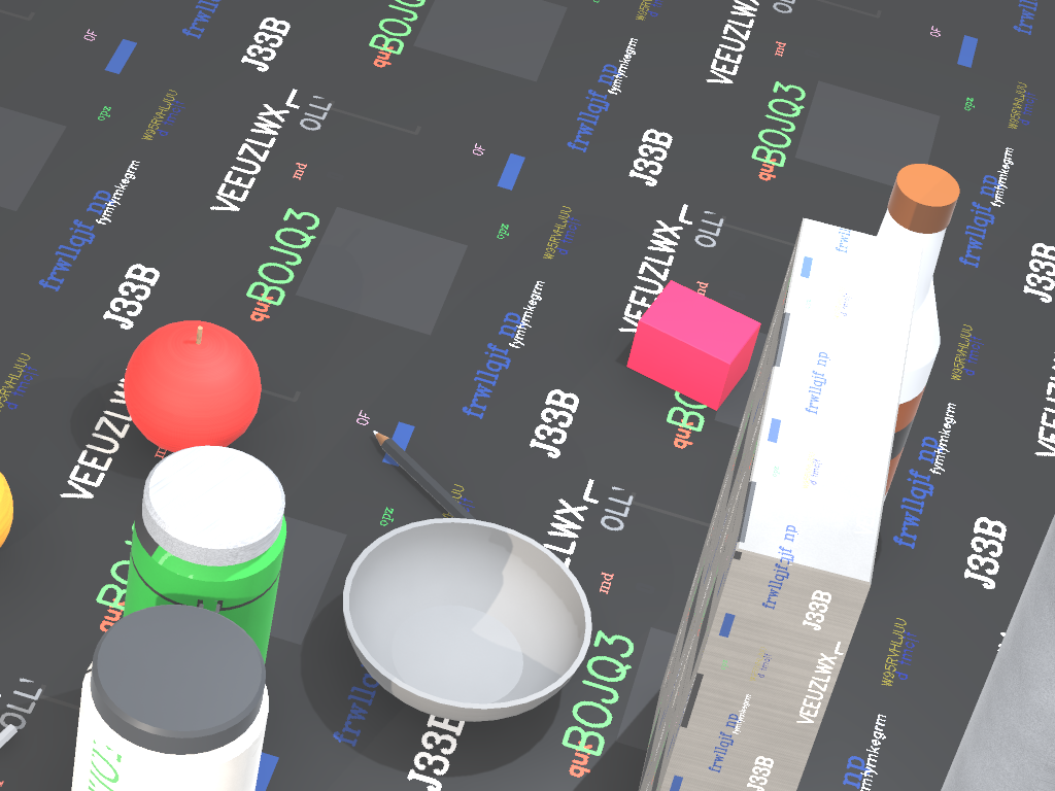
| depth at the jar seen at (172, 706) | 130 cm |
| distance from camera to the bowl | 152.9 cm |
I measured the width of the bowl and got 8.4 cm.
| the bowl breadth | 8.4 cm |
